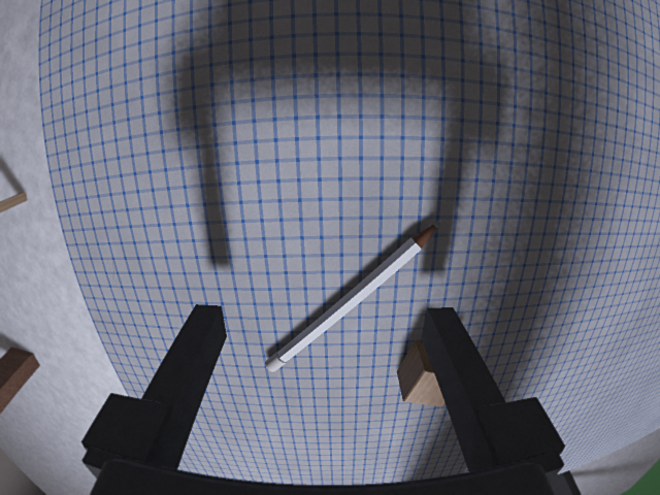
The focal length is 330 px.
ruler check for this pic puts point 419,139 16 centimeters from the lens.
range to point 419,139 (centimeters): 16
